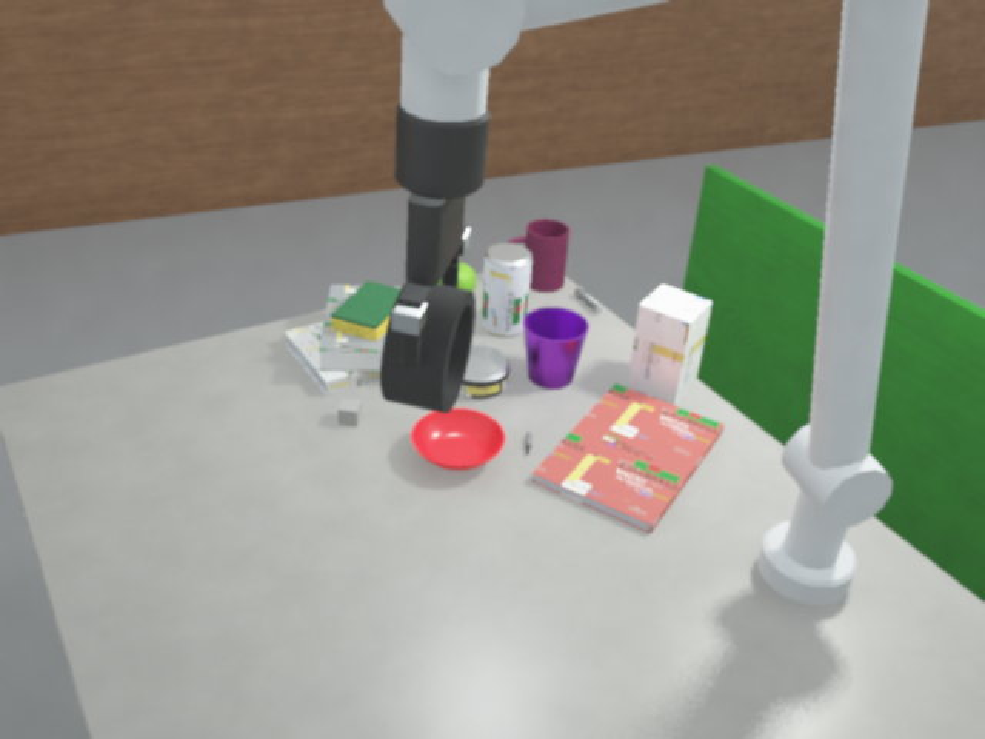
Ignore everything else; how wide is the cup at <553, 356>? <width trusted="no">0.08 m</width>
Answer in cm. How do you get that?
Distance ≈ 128.0 cm
Opposite edges: (525, 347), (582, 347)
Size in pixels = 582 − 525 = 57 px
Focal length ≈ 980 px
Actual size = distance × size in pixels / focal length = 128.0 × 57 / 980 = 7.4 cm
